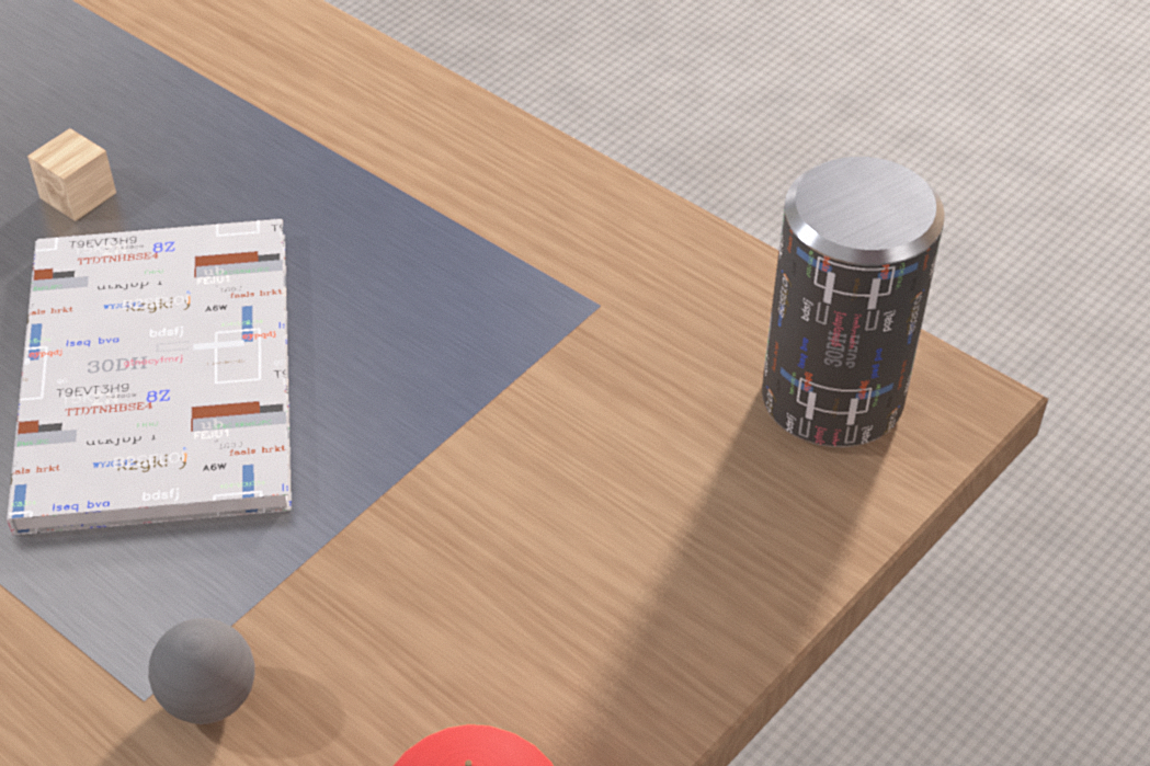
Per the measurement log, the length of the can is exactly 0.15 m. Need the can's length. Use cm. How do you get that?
Actual size ≈ 15.0 cm (your figure)
There's nothing to calculate: the length is 15.0 cm.
